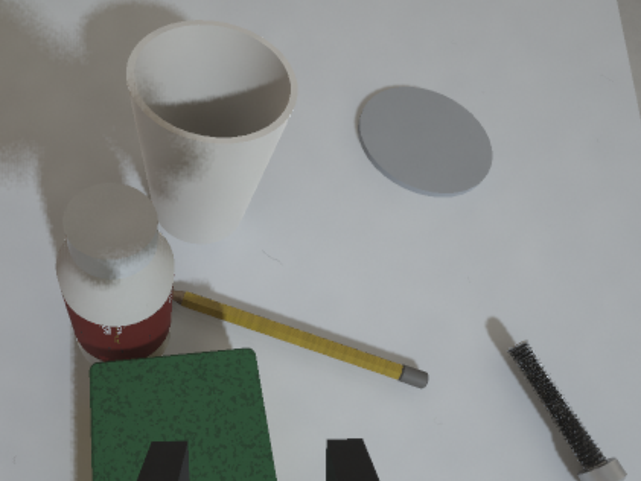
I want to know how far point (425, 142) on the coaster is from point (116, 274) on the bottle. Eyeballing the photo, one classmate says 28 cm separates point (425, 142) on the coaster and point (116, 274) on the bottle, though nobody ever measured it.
about 24 cm
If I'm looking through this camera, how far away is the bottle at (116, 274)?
about 17.6 cm
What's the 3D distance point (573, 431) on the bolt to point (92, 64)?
about 33.1 cm
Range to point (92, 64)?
about 33.3 cm
